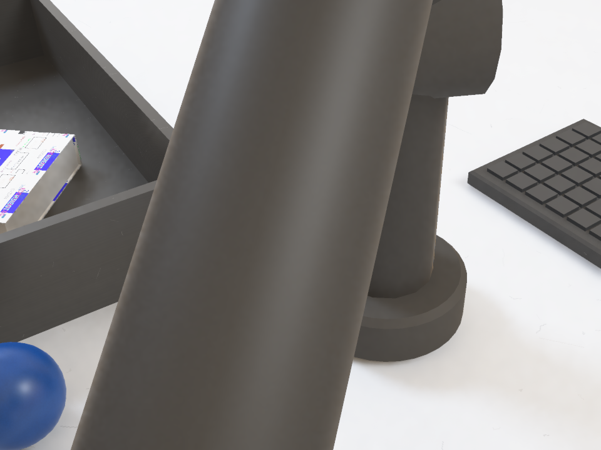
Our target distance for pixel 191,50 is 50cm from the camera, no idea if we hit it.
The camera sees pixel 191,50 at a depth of 81cm.
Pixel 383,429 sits 42cm from the camera.
